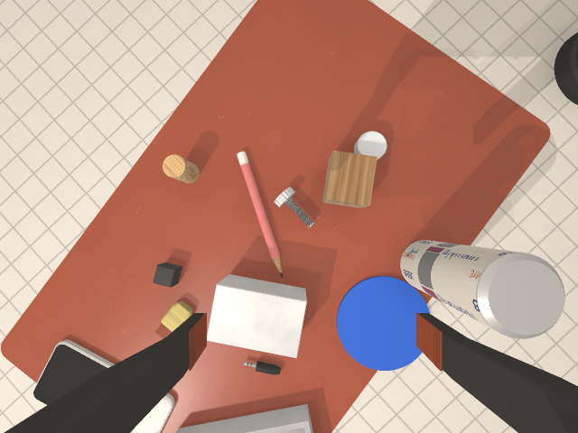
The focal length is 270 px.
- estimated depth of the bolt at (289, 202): 28.9 cm
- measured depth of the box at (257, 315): 25.1 cm
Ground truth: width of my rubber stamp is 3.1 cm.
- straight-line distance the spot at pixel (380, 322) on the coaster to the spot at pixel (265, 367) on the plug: 13.3 cm
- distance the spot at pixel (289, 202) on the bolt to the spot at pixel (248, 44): 18.8 cm
